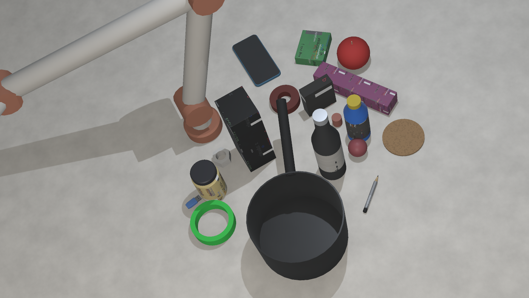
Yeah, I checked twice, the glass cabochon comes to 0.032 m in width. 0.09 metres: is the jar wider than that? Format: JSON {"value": false}
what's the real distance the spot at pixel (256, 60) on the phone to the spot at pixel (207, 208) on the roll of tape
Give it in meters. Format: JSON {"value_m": 0.4}
